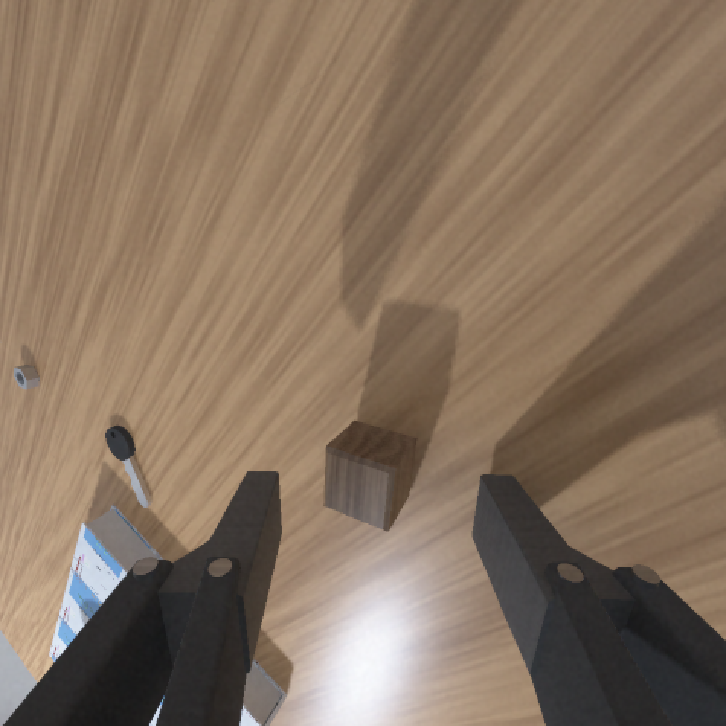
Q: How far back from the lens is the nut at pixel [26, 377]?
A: roughly 21.6 cm
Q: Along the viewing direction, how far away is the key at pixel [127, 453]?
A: roughly 19.6 cm
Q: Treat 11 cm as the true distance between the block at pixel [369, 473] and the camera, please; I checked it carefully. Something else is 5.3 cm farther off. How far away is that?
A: 16.3 cm
